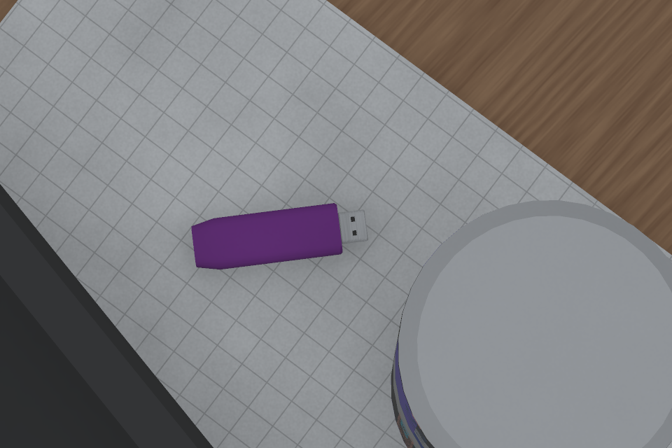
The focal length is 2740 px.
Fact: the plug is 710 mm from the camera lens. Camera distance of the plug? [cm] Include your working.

Depth = 71.0 cm (from the question)
Answer: 71.0 cm
